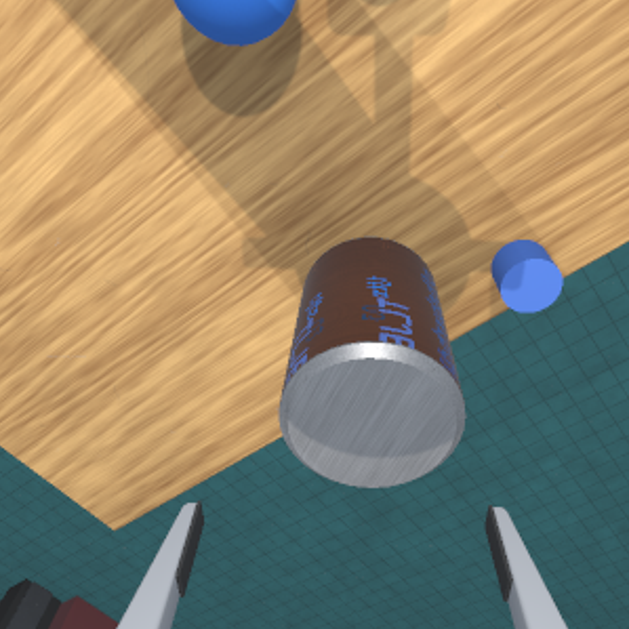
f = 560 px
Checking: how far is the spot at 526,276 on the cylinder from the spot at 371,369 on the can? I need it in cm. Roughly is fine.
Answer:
Roughly 12 cm.
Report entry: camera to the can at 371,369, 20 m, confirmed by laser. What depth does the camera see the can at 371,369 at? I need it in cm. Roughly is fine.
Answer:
About 20 cm, going by the photo. Is 20 m a typo?
